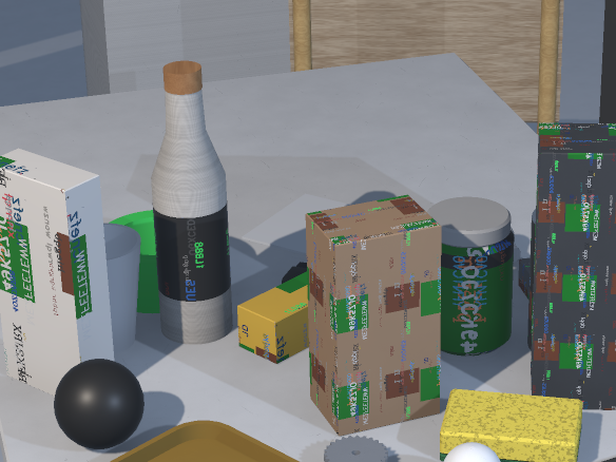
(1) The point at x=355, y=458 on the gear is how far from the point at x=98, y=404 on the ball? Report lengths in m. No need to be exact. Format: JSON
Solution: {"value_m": 0.2}
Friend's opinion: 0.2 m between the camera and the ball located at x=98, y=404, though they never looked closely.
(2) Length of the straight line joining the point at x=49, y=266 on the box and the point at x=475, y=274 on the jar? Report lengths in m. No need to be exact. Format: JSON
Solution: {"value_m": 0.3}
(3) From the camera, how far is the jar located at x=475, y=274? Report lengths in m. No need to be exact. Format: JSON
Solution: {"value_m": 1.4}
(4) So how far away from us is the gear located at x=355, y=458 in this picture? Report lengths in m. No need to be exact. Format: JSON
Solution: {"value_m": 1.3}
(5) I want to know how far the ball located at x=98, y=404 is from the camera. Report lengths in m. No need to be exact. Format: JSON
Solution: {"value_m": 1.3}
